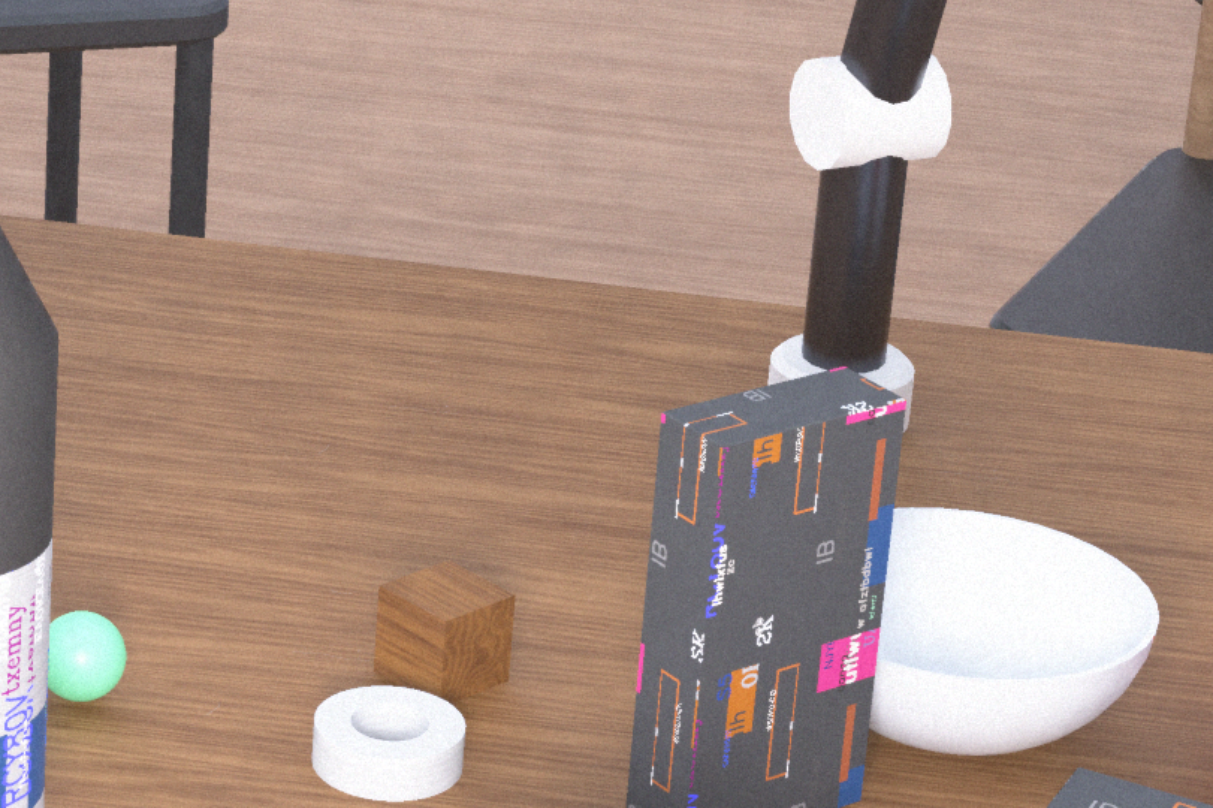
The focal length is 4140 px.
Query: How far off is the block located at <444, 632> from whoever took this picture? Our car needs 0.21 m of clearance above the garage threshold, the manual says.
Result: 1.72 m
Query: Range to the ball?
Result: 1.7 m
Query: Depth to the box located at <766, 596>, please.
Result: 1.6 m
